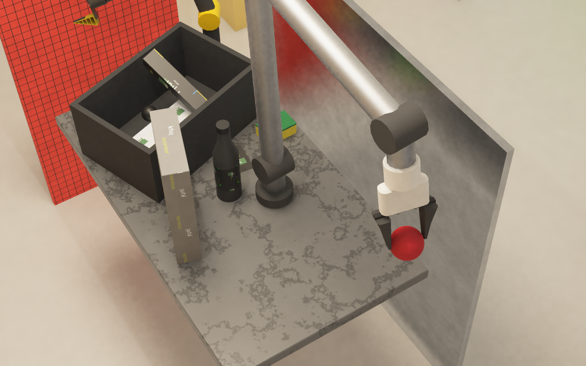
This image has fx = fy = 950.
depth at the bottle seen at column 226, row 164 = 2.13 m
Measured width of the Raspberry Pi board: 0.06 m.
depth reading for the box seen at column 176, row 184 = 1.92 m
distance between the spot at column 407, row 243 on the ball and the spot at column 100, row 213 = 1.57 m
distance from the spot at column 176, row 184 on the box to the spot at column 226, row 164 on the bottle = 0.24 m
